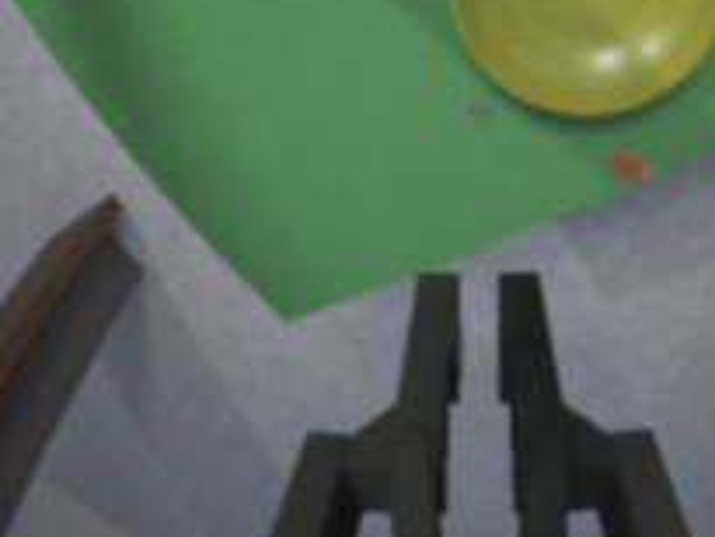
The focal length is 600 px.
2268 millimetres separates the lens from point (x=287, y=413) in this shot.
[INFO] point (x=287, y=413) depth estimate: 2268 millimetres
